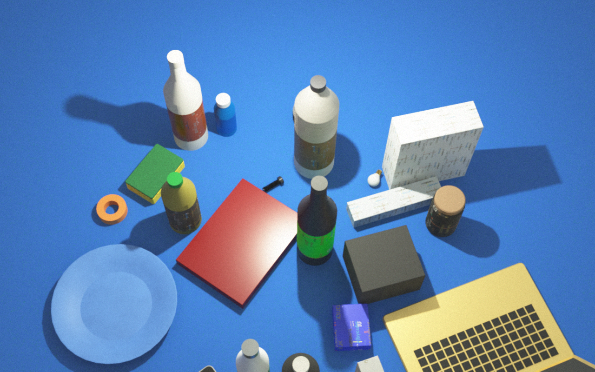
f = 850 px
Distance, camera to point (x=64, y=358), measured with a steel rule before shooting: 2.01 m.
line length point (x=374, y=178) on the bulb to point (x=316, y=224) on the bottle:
0.34 m
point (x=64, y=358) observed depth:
2.01 m
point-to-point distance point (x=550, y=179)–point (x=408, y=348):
0.61 m
